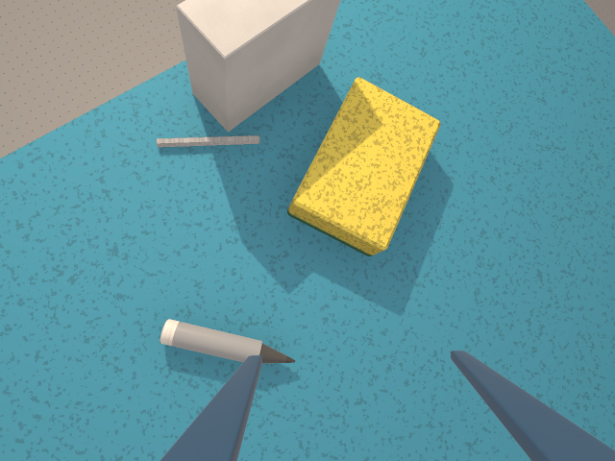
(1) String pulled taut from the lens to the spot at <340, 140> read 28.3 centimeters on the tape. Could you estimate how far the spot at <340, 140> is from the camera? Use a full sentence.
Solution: Seen from the camera, the spot at <340, 140> lies at a depth of 28.3 centimeters.
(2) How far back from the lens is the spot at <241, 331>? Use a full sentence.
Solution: Along the camera's viewing axis, the spot at <241, 331> is 27.7 centimeters out.
